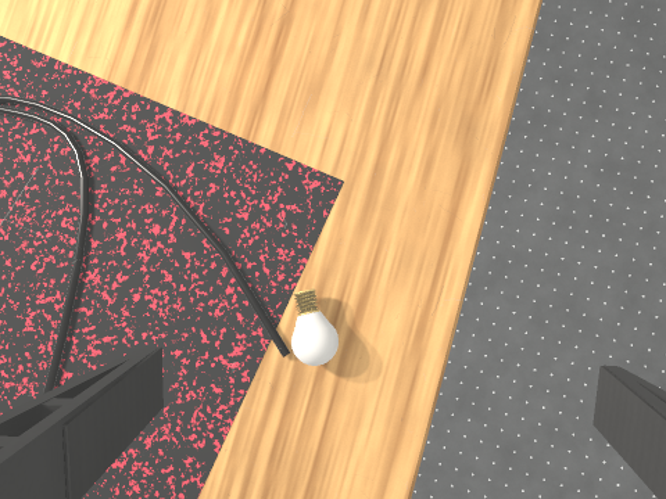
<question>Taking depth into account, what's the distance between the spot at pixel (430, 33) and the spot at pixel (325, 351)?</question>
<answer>Approx. 213mm.</answer>
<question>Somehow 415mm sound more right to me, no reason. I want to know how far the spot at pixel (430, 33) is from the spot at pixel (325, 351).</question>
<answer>Approx. 213mm.</answer>
